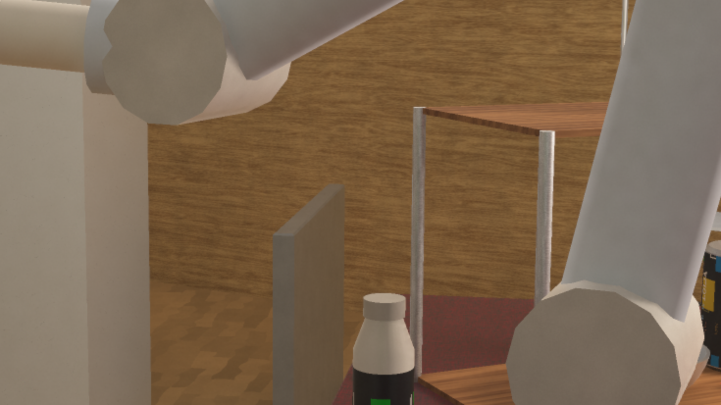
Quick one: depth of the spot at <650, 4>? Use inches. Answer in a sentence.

The range from the camera to the spot at <650, 4> is 26.2 inches.

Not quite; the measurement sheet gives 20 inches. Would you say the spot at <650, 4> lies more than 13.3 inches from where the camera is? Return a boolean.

true

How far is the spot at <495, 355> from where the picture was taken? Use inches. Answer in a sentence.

The distance from the camera to the spot at <495, 355> is 36.6 inches.

